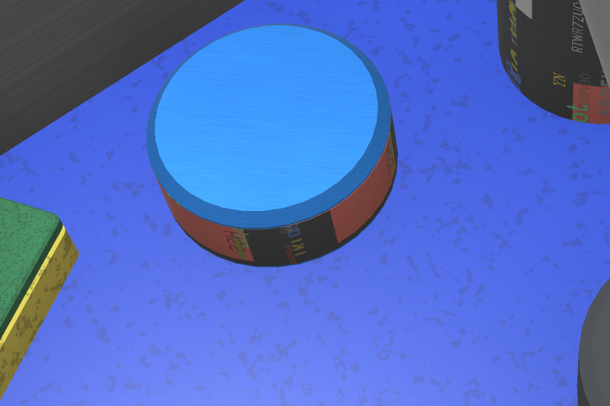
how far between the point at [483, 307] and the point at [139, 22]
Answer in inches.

About 6.6 inches apart.

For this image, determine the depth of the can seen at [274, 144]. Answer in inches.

Roughly 18.6 inches from the viewpoint.

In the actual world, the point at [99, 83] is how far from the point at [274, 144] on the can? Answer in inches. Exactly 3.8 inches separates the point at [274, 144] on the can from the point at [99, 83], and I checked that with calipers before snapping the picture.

You said it's 3.8 inches.

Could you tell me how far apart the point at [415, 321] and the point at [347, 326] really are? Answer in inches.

0.9 inches

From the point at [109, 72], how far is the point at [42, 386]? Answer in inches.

I get 5 inches.

